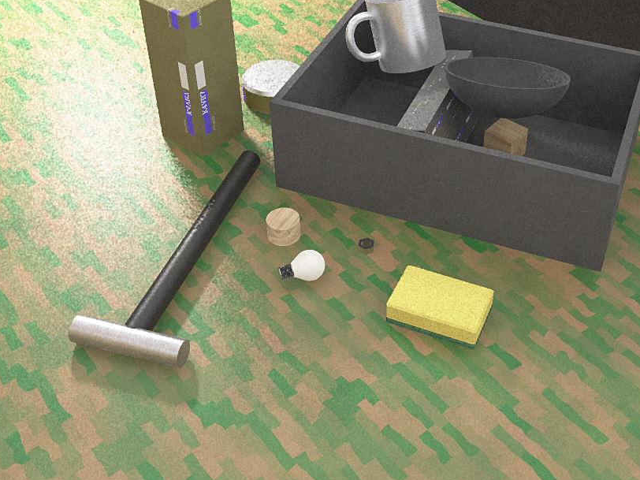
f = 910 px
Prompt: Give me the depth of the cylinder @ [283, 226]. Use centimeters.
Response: 96.6 centimetres.

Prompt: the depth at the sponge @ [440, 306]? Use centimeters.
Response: 87.7 centimetres.

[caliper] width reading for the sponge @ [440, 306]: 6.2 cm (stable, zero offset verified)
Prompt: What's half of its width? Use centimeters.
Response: 3.1 centimetres.

